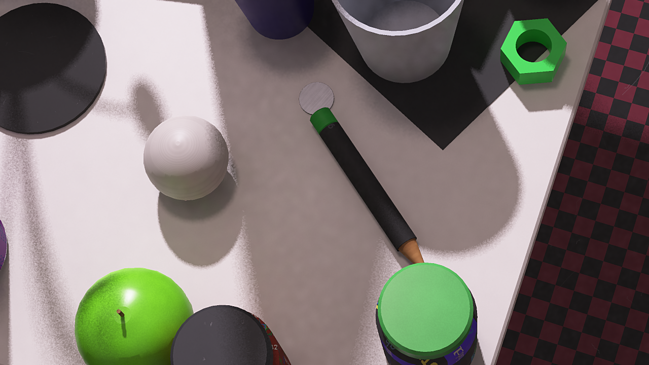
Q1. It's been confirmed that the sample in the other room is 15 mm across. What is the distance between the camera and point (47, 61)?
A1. About 1009 mm.

